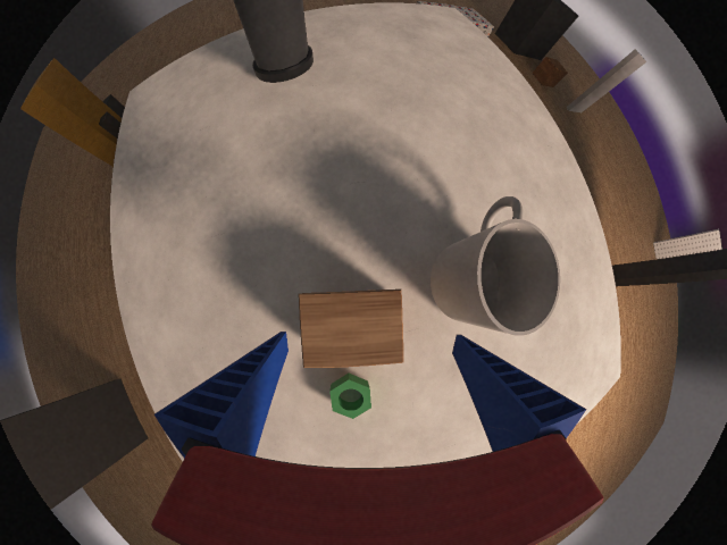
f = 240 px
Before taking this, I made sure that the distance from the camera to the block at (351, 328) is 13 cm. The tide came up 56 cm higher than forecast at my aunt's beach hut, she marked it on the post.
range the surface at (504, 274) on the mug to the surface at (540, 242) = 6 cm
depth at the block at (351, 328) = 13 cm
